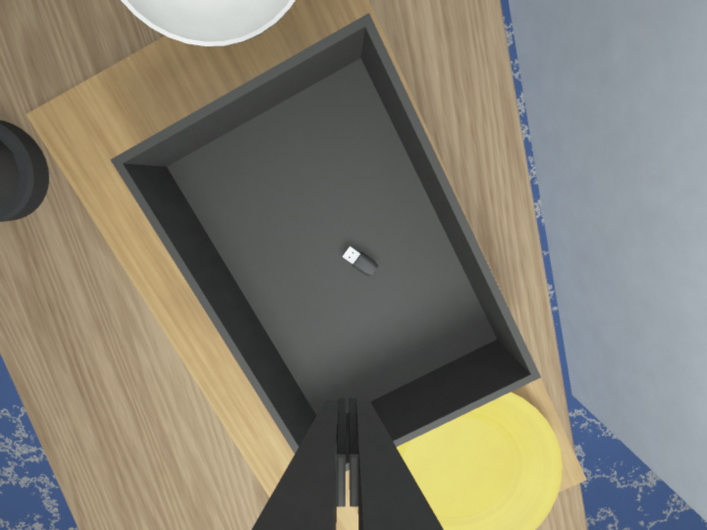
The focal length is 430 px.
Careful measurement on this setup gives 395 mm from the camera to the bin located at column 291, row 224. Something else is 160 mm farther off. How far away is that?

555 mm.

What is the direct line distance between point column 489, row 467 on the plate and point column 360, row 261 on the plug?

Approx. 260 mm.

